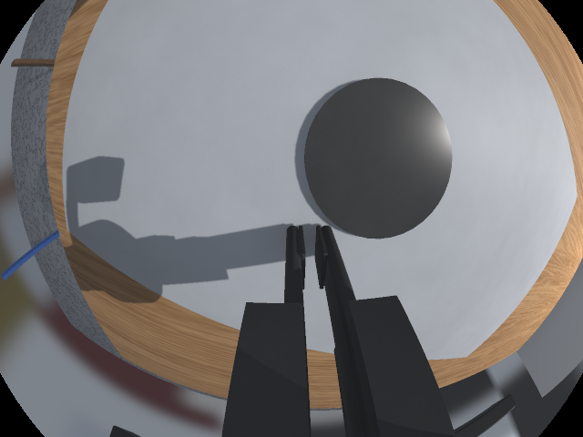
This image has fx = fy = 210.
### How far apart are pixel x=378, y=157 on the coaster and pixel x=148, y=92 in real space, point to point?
13.9 centimeters.

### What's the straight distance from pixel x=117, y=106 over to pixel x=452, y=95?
21.4 centimeters.

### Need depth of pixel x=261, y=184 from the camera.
10.9 centimeters.

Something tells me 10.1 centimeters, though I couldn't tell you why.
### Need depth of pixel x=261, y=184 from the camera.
10.9 centimeters.

